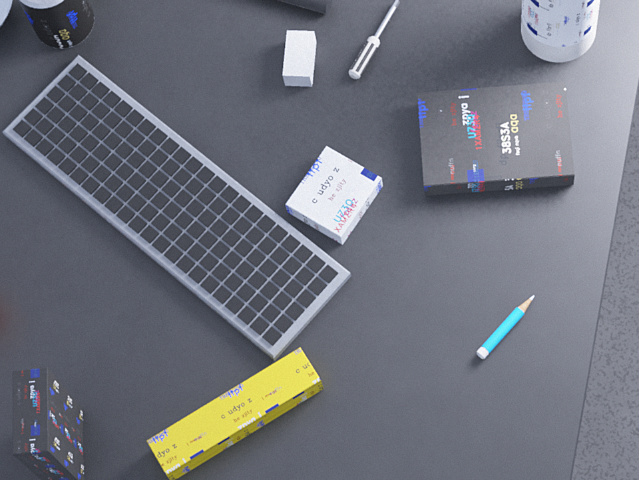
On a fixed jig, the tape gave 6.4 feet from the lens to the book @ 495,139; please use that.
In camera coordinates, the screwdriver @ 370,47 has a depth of 6.6 feet.
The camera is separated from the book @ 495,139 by 6.4 feet.
